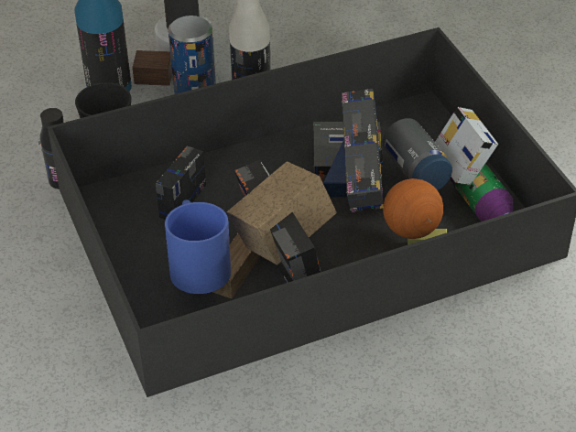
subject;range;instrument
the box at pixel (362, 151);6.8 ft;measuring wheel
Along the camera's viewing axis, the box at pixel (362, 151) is 6.8 ft out.
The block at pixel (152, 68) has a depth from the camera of 7.9 ft.
